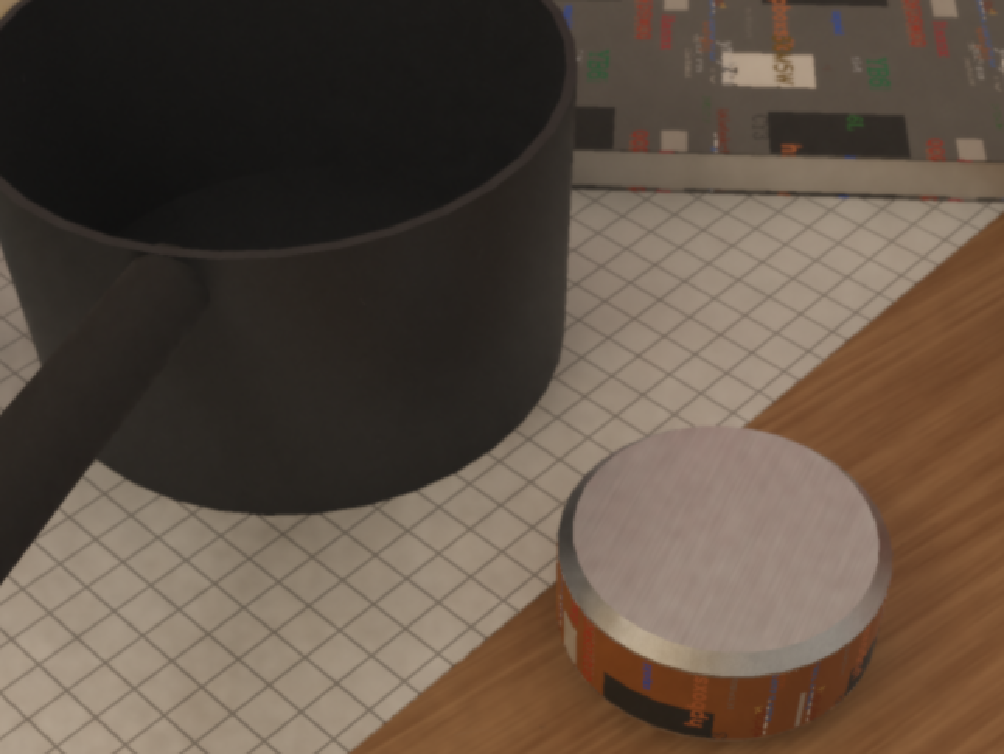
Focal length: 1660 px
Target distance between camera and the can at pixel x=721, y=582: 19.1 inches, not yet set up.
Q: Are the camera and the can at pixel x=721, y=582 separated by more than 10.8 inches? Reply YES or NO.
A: YES
